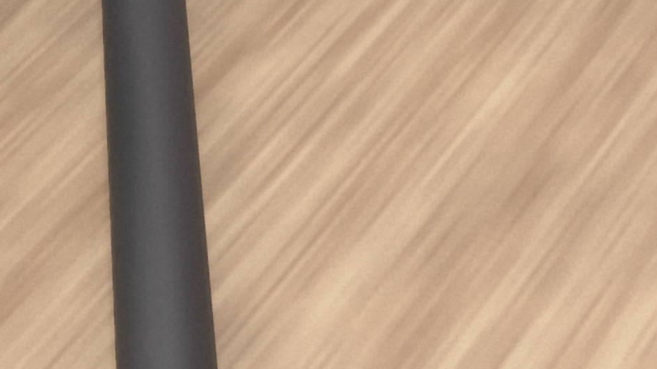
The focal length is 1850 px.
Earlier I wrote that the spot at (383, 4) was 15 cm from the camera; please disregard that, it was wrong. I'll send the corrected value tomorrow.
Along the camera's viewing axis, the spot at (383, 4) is 56.7 cm out.
